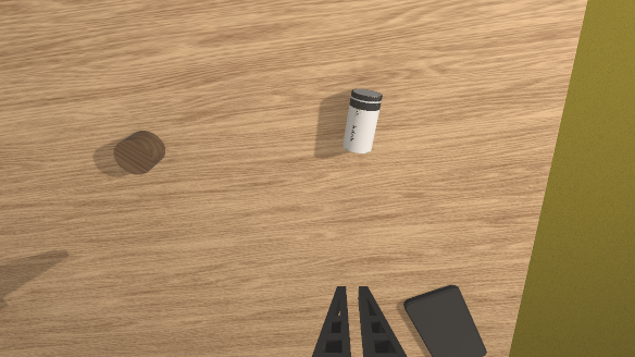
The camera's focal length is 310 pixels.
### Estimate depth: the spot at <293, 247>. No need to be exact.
36 cm

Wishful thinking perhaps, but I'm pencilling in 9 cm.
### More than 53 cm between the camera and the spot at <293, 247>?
nope

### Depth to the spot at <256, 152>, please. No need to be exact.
30 cm

